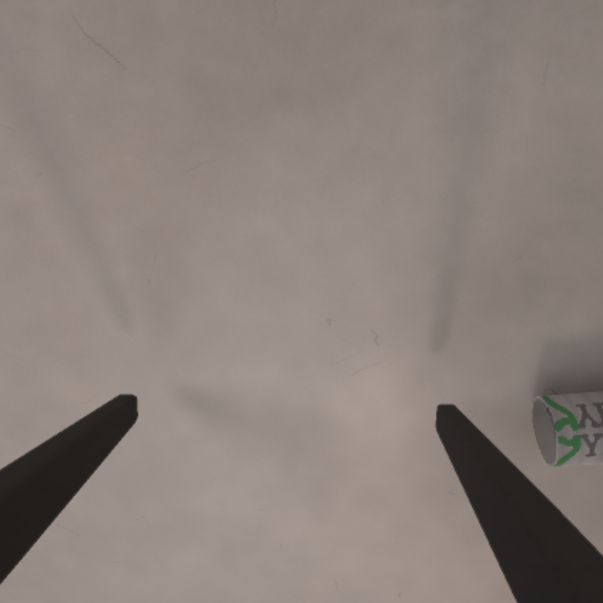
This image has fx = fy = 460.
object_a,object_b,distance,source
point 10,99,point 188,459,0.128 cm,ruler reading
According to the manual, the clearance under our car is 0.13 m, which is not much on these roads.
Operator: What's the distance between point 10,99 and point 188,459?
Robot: I think there's been a mix-up: it looks like 0.128 m, not 0.128 cm.
